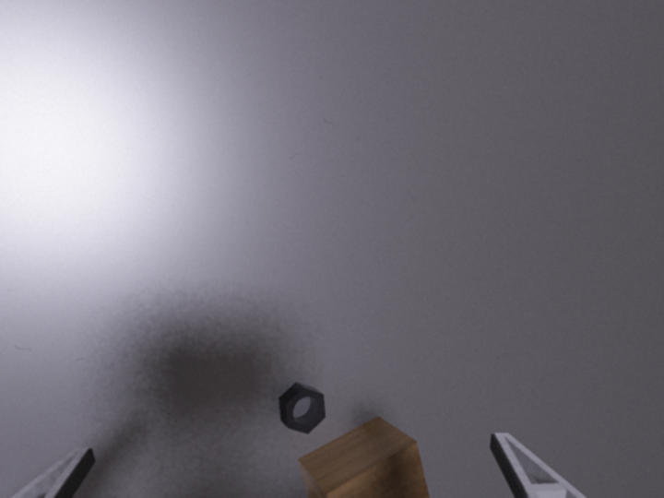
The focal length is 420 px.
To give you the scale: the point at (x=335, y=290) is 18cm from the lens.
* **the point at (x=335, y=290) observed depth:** 18cm
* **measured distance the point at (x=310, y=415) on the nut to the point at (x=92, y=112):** 13.7cm
